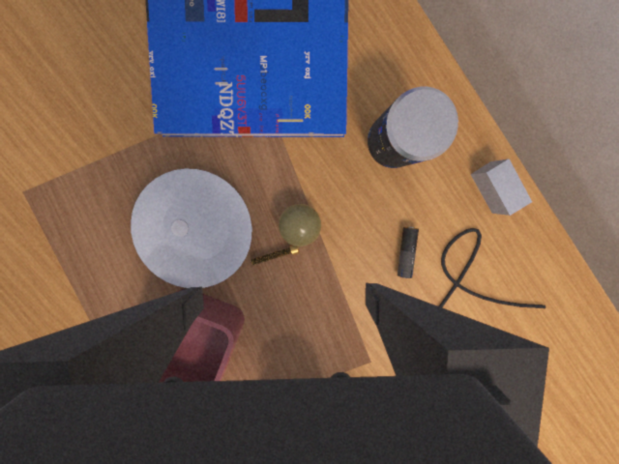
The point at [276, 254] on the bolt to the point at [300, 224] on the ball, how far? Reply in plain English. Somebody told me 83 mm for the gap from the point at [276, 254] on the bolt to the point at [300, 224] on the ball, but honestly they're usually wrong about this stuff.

I get 74 mm.

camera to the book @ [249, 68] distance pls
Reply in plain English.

Estimated at 381 mm.

